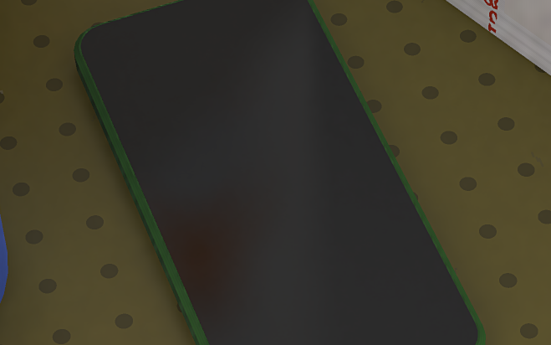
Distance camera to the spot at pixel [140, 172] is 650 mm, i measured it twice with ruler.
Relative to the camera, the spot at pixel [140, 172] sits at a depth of 650 mm.
